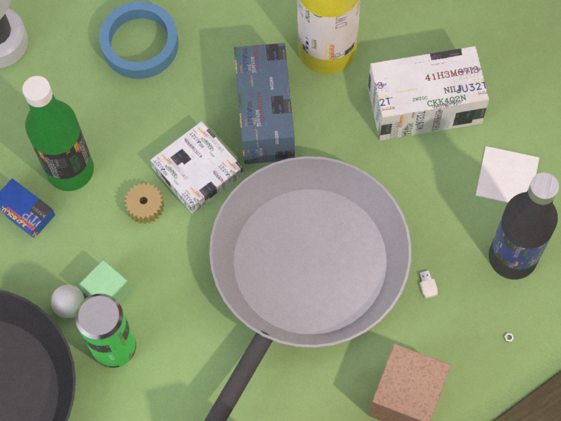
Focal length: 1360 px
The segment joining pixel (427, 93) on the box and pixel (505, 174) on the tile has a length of 14 cm.
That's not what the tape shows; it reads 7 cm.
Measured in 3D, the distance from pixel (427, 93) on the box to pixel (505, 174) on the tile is 7 cm.
